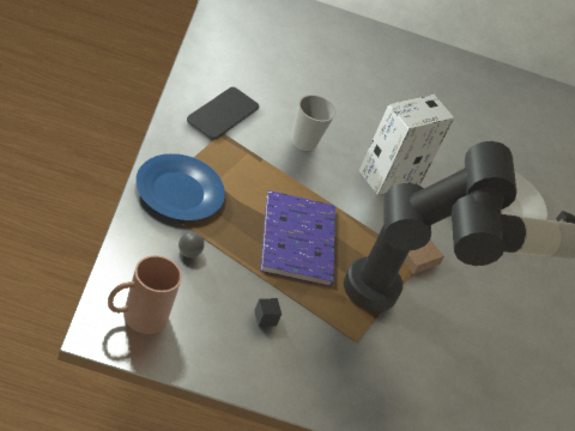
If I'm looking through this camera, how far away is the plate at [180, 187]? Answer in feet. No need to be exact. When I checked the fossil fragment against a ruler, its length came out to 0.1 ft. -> Measured from the camera, the plate at [180, 187] is 7 ft away.
